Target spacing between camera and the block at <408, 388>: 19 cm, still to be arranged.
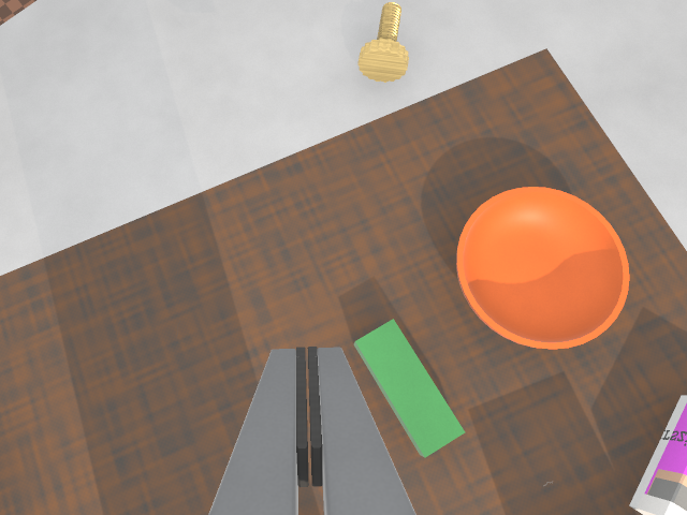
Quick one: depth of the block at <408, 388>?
24.7 cm.
